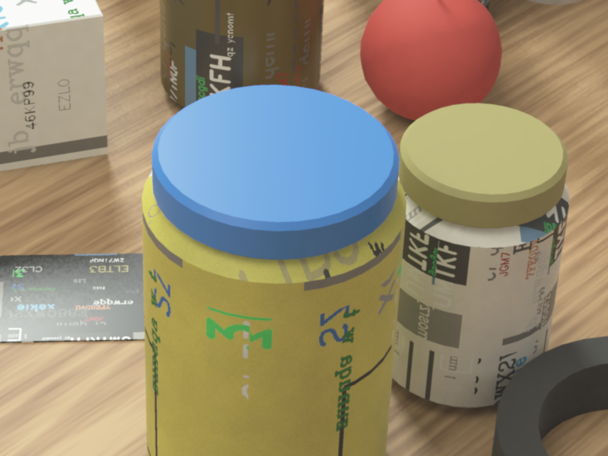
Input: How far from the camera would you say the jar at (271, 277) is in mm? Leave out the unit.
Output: 605
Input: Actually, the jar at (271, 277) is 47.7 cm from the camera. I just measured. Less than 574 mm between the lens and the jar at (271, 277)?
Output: yes
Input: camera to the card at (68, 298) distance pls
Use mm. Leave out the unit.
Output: 614
